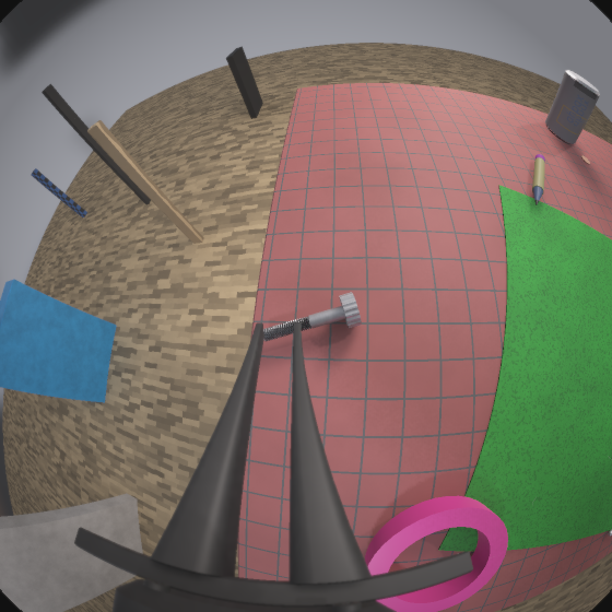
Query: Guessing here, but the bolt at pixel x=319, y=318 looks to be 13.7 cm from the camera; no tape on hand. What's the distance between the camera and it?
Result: 17.7 cm
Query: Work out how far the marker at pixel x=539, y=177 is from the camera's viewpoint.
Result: 18.1 cm
